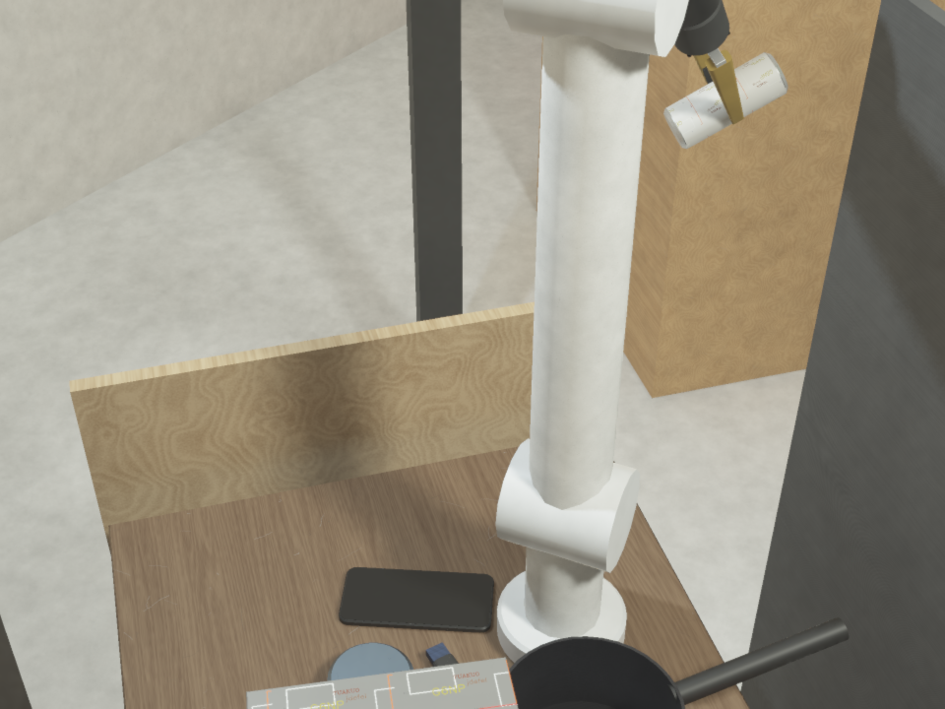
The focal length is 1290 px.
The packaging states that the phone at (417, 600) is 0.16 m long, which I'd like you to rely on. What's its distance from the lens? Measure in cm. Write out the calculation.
Physical size = 16.0 cm, as given
Edge pixels: (342, 595), (491, 603)
Apparent size = sqrt((491 - 342)^2 + (603 - 595)^2) = 149 px
Distance = focal length * physical size / apparent size = 1290 * 16.0 / 149 = 138.5 cm
